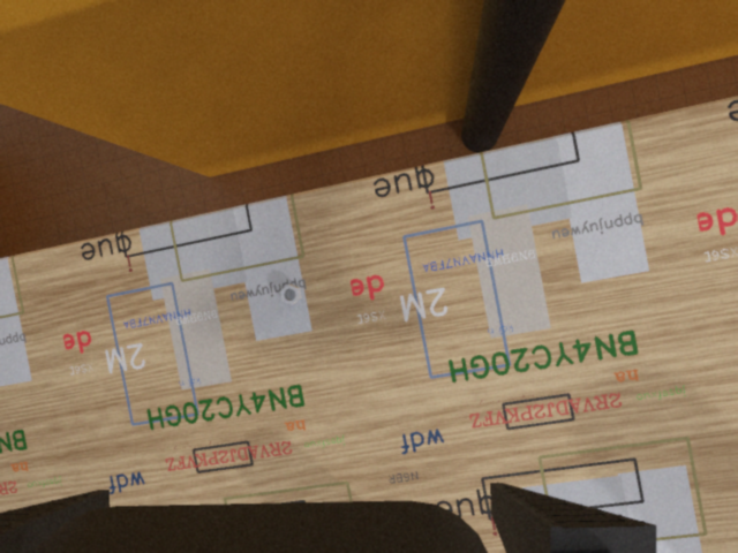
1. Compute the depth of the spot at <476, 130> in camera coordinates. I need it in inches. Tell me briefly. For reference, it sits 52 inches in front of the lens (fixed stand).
That's given as 52 inches.
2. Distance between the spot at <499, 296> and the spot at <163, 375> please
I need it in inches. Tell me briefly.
Straight line: 13 inches.
